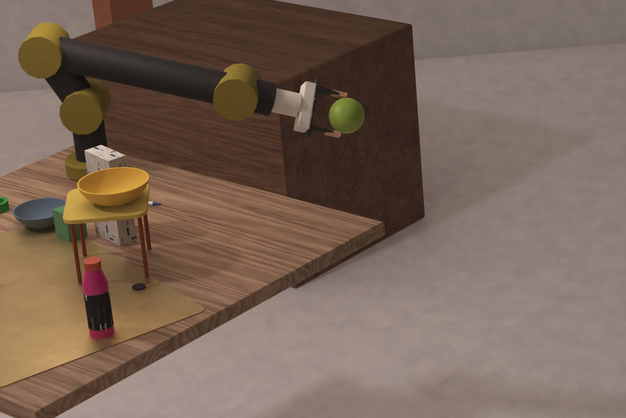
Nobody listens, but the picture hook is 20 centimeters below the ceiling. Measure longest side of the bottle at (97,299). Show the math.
Depth ≈ 321.0 cm
Edges: (91, 257), (102, 338)
Span in the image = √((102 − 91)² + (338 − 257)²) = 82 px
Focal length ≈ 1900 px
Physical span = depth × span in the image ÷ focal length = 321.0 × 82 ÷ 1900 = 13.9 cm
